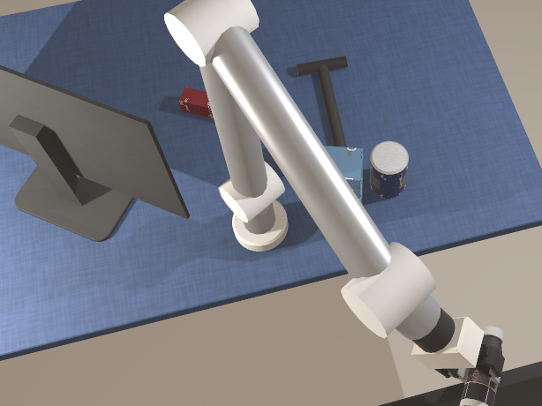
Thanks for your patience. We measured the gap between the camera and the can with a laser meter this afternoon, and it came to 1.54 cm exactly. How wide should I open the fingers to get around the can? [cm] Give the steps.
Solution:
1.54 cm can't be right, so I'll go by the picture.
Depth ≈ 154.0 cm
Endpoints: (370, 169), (407, 169)
Span in pixels = 407 − 370 = 37 px
Focal length ≈ 810 px
Real span = depth × span in pixels / focal length = 154.0 × 37 / 810 = 7.0 cm
